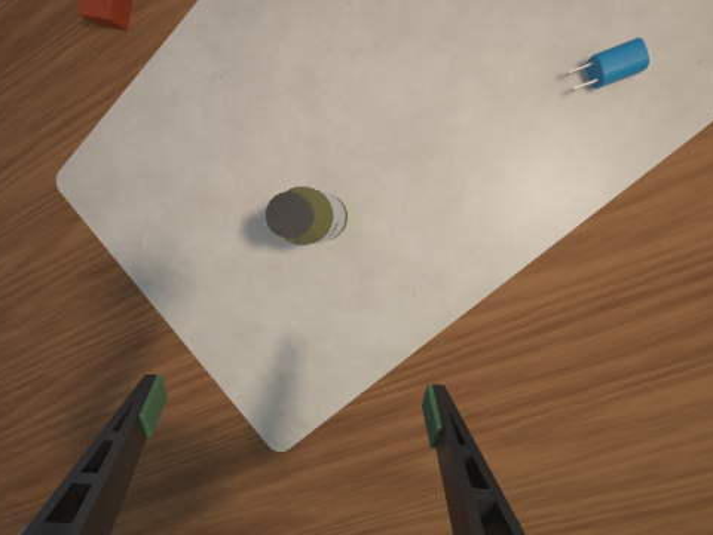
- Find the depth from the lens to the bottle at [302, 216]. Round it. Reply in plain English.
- The bottle at [302, 216] sits about 0.27 m away.
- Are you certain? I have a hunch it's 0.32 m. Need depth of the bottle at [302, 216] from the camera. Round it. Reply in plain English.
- Approximately 0.27 m.
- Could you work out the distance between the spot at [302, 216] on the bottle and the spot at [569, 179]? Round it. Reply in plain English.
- About 0.22 m apart.
